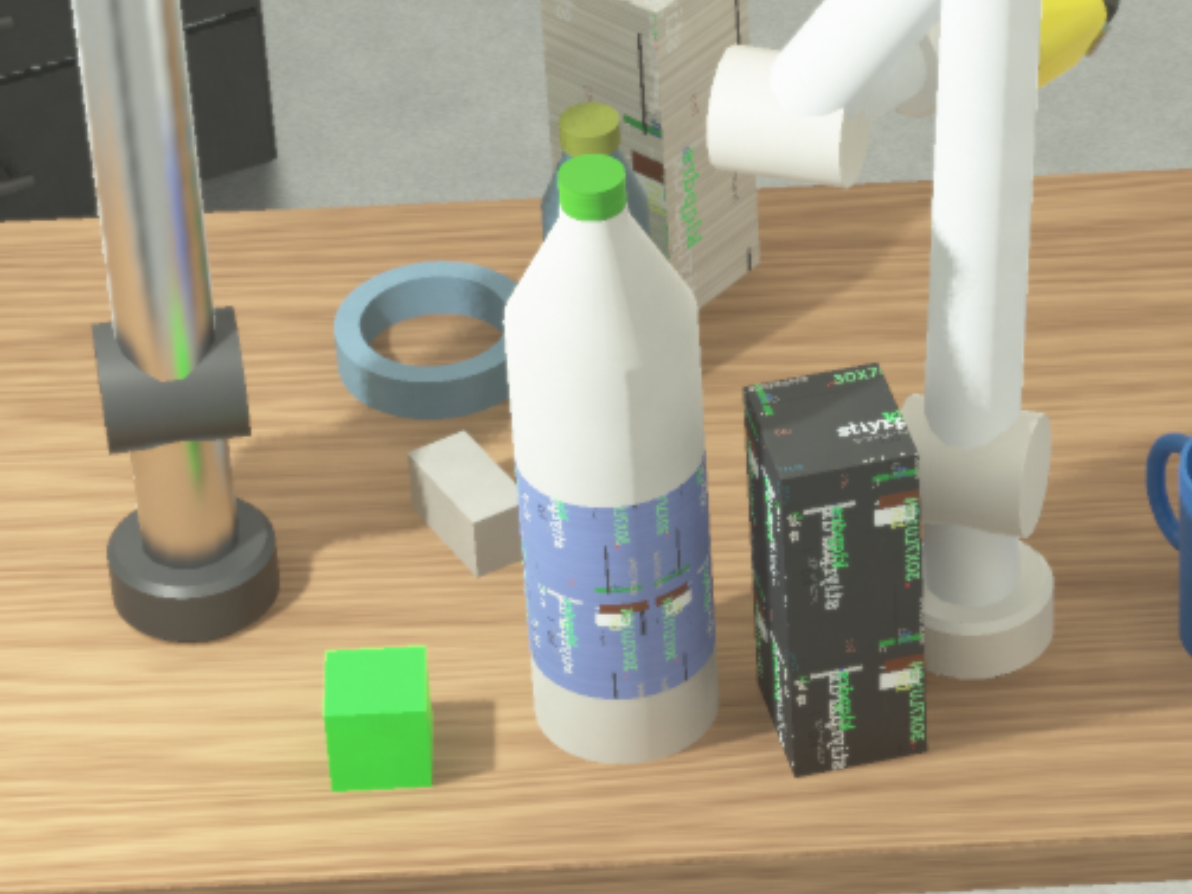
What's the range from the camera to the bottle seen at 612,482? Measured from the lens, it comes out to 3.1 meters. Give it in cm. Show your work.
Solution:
Depth = 310.0 cm (from the question)
So the depth is 310.0 cm.
